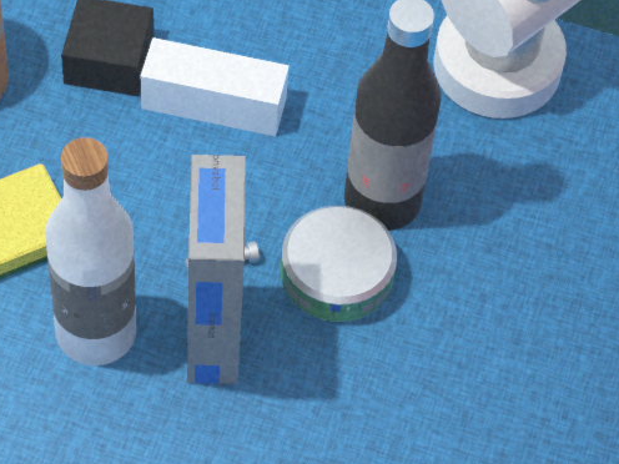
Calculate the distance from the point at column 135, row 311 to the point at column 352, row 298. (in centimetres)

16 centimetres

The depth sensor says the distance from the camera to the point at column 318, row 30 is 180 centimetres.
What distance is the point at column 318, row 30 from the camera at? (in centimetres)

180 centimetres

